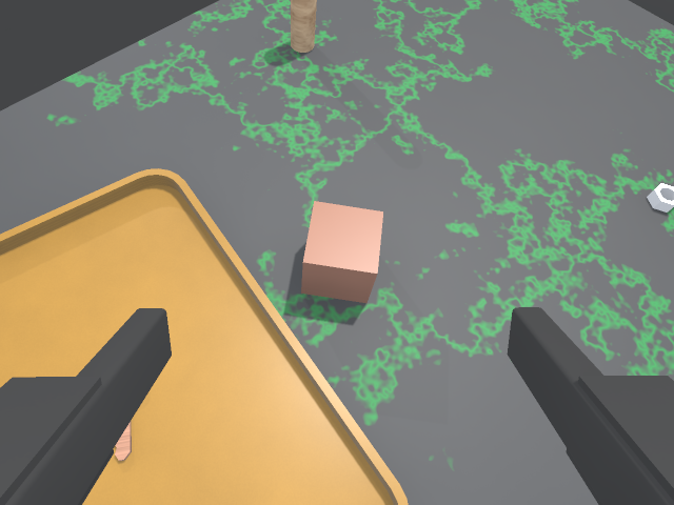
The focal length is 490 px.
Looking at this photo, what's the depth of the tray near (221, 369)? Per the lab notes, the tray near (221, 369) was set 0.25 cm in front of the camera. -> Roughly 0.25 metres. The 0.25 cm figure must have the wrong number or unit.
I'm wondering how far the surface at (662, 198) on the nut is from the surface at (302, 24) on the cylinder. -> 0.271 metres
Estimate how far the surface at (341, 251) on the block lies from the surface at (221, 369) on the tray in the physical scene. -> 0.085 metres
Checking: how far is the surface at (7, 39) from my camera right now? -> 1.658 metres
